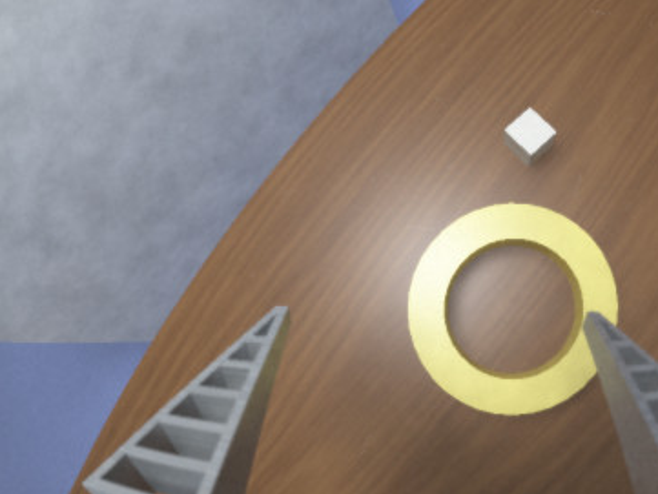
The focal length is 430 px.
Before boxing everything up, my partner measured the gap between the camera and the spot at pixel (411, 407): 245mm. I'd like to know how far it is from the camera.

245mm

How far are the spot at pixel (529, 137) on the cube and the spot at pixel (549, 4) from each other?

Approximately 124mm

